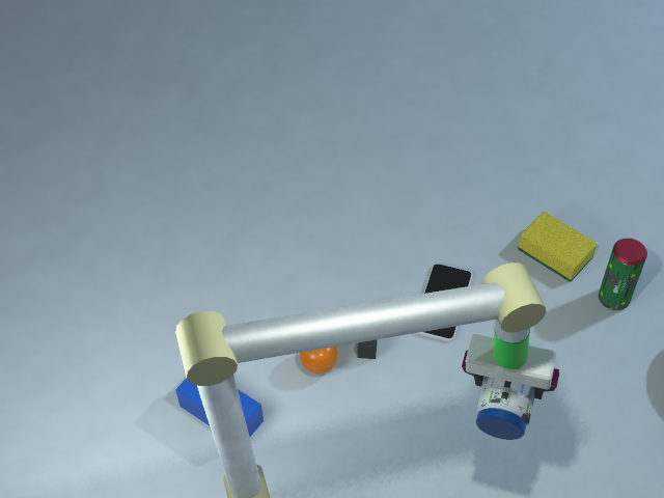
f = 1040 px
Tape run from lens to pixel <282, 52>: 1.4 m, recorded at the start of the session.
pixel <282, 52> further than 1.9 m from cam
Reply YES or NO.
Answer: NO.
